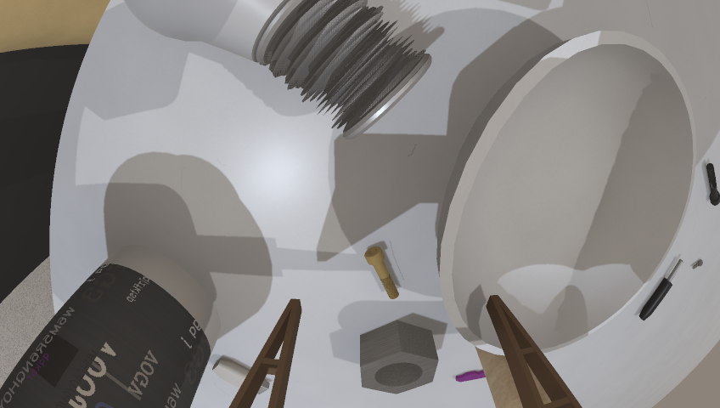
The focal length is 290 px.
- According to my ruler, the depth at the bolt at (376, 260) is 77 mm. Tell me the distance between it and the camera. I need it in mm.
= 77
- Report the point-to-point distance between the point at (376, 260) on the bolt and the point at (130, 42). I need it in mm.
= 95
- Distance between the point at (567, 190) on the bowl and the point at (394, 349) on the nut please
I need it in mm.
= 73
